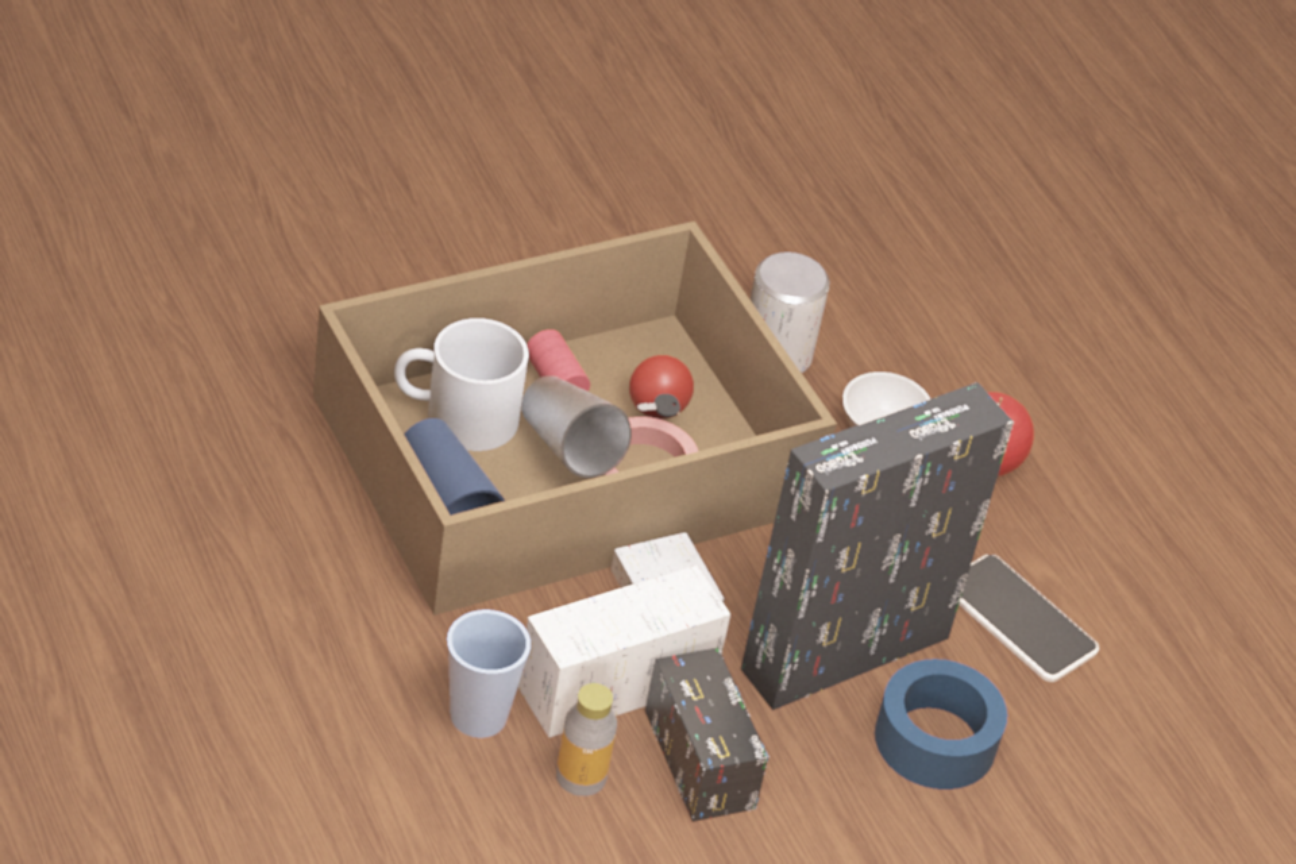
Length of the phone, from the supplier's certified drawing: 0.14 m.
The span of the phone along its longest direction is 0.14 m.
